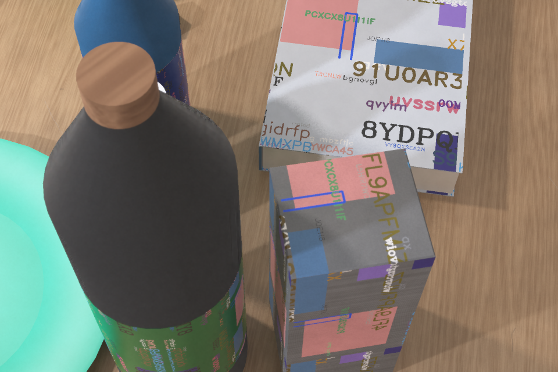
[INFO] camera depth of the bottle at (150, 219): 38.4 centimeters.
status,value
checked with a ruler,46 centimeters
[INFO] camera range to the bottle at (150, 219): 46 centimeters.
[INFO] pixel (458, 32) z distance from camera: 85.1 centimeters.
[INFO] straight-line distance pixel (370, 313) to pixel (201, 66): 36.4 centimeters.
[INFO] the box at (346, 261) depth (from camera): 53.9 centimeters.
